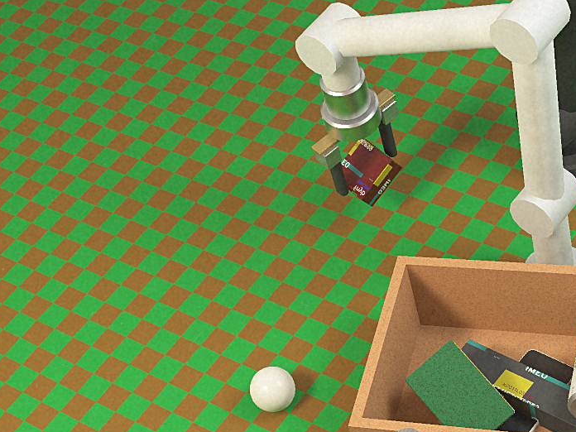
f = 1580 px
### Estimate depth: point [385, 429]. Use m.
Roughly 1.78 metres

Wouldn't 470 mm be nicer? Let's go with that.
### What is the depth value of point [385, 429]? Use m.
Roughly 1.78 metres

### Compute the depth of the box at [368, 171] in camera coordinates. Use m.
Roughly 2.11 metres

